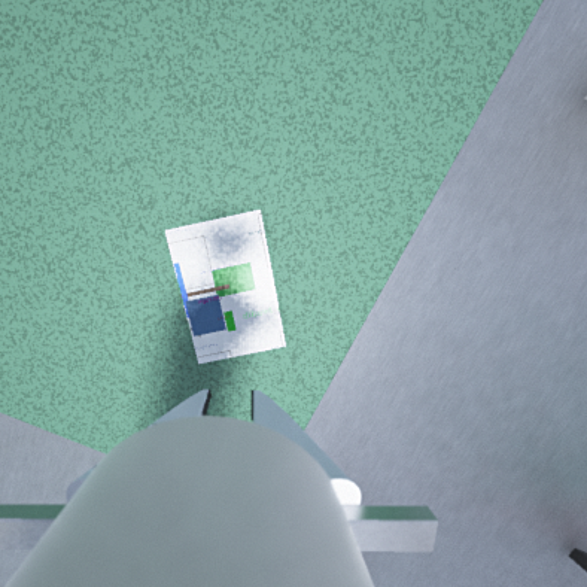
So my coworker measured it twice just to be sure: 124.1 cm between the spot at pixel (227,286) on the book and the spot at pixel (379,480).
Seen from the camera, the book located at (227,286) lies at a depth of 43.6 cm.
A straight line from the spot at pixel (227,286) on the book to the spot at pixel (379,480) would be 124.1 cm long.
